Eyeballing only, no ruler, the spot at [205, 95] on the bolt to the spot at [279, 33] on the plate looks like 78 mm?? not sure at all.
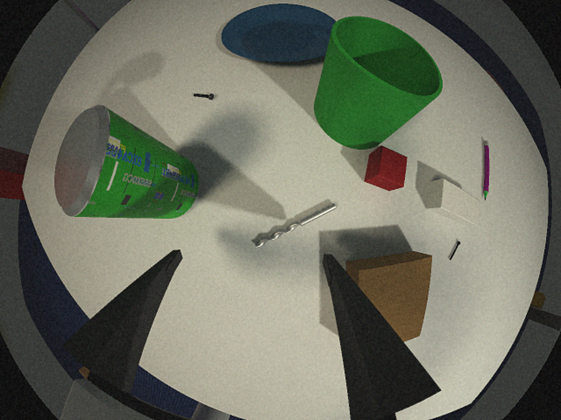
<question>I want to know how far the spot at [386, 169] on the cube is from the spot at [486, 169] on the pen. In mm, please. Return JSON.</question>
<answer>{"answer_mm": 229}</answer>
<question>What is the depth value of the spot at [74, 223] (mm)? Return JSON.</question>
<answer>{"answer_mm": 181}</answer>
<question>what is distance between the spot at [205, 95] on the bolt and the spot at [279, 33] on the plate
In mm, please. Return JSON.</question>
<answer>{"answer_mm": 140}</answer>
